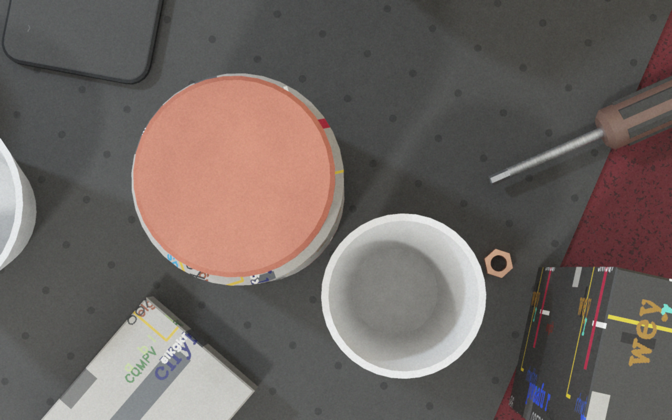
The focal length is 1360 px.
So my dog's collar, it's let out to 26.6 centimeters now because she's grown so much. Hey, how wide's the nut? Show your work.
Distance ≈ 68.2 cm
Opposite edges: (483, 258), (512, 267)
Size in the image = √((512 − 483)² + (267 − 258)²) = 30 px
Actual size = distance × size in the image / focal length = 68.2 × 30 / 1360 = 1.5 cm
